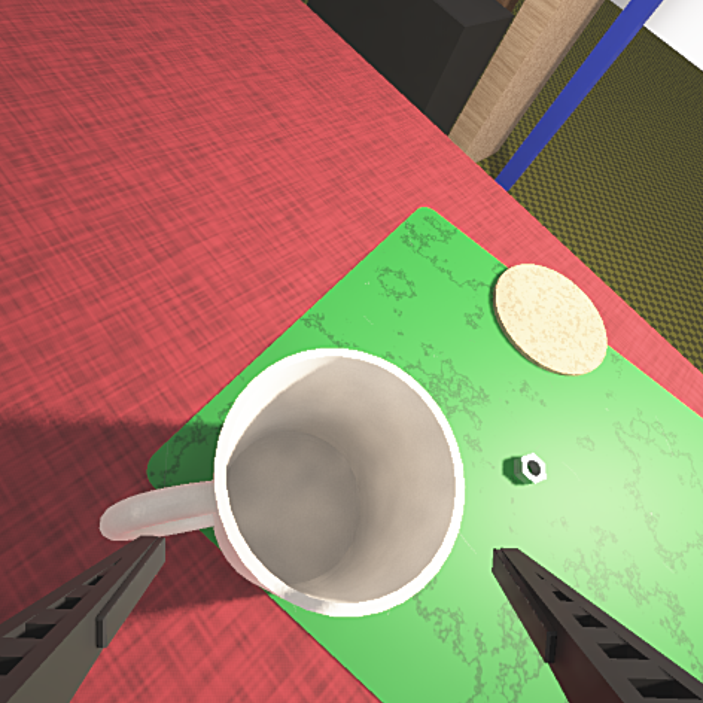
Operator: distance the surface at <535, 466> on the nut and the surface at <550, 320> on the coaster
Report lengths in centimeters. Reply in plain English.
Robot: They're about 12.3 centimeters apart.
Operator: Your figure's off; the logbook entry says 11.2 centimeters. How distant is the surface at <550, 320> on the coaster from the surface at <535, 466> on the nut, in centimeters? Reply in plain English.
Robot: It comes to 11.2 centimeters.
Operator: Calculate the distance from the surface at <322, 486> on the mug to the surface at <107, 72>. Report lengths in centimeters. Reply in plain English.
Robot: Straight line: 32.1 centimeters.
